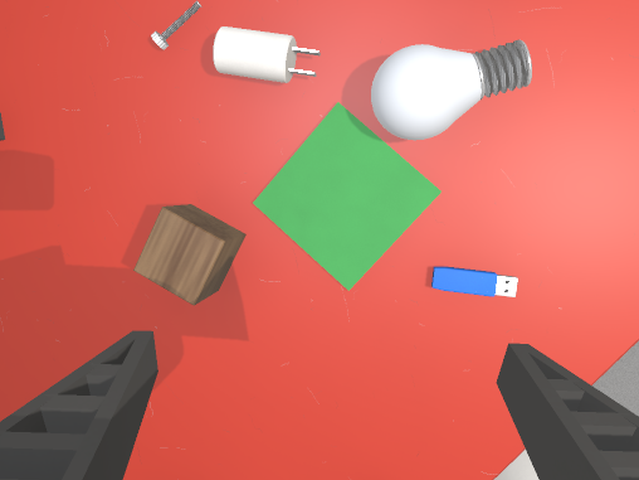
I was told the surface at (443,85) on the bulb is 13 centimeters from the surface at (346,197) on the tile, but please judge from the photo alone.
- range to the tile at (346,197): 29.9 centimeters
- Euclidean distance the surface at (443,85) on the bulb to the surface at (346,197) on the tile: 9.1 centimeters
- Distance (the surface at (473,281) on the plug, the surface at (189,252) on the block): 17.2 centimeters
